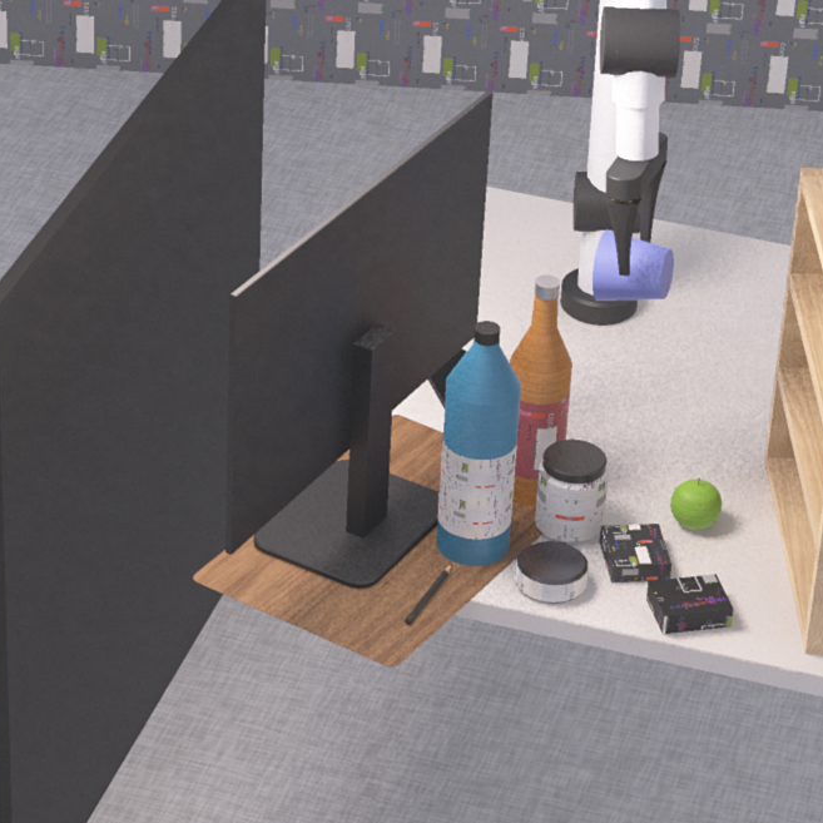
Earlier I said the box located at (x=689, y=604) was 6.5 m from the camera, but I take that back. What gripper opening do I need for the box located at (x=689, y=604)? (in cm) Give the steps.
Distance ≈ 398.0 cm
Edges: (650, 608), (728, 599)
Size in pixels = sqrt((728 - 650)^2 + (608 - 599)^2) = 79 px
Focal length ≈ 3390 px
Actual size = distance * size in pixels / focal length = 398.0 * 79 / 3390 = 9.3 cm
